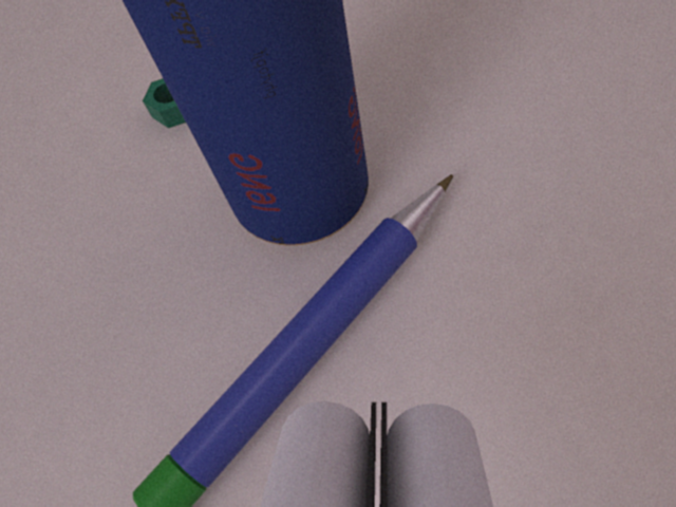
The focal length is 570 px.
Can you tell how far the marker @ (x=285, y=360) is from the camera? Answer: roughly 17.2cm
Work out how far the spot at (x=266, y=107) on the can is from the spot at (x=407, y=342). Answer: roughly 8.7cm
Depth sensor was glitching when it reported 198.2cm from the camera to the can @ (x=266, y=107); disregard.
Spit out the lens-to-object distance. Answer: roughly 14.7cm
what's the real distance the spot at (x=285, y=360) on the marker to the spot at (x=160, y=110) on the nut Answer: roughly 12.7cm
